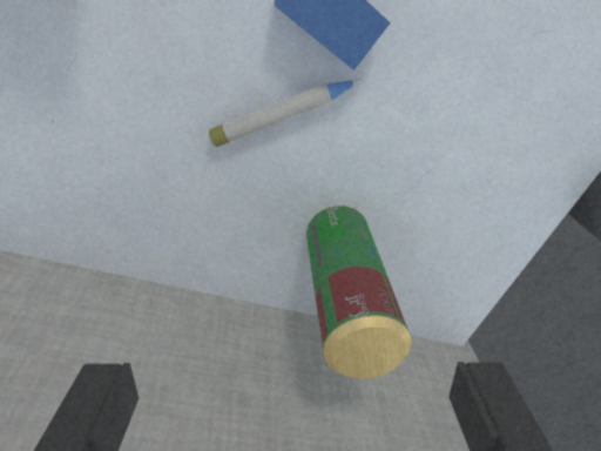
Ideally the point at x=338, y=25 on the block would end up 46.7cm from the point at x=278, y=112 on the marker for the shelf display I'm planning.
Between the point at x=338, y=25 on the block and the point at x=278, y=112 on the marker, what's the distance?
6.8cm
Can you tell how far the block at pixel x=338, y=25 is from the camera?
24.7cm
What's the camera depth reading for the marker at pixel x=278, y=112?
28.6cm
